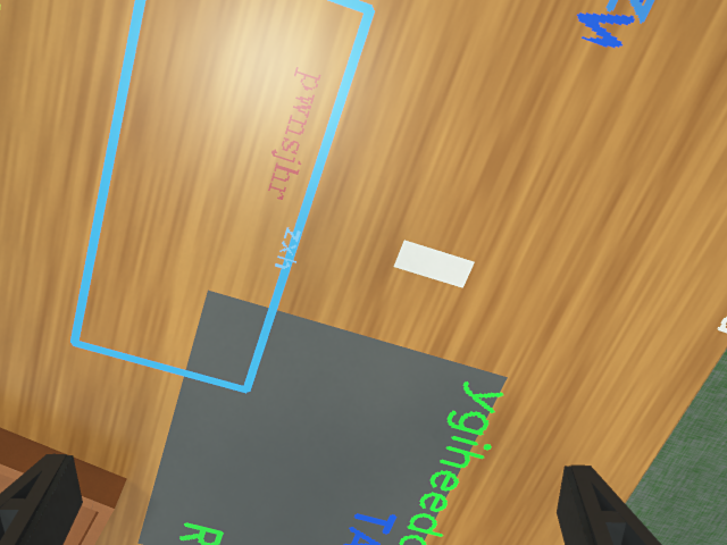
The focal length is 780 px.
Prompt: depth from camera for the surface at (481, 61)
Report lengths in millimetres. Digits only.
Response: 252

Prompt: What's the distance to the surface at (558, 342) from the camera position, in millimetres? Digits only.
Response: 301

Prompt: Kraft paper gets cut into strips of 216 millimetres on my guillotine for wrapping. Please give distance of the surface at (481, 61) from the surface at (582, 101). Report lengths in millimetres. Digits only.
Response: 37

